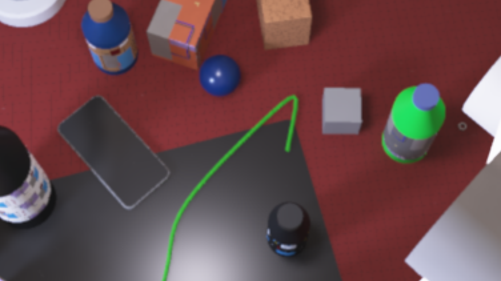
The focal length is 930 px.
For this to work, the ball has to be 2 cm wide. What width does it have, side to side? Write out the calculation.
Depth ≈ 123.8 cm
Opposite edges: (199, 75), (240, 75)
Size in pixels = 240 - 199 = 41 px
Actual size = depth * size in pixels / focal length = 123.8 * 41 / 930 = 5.5 cm
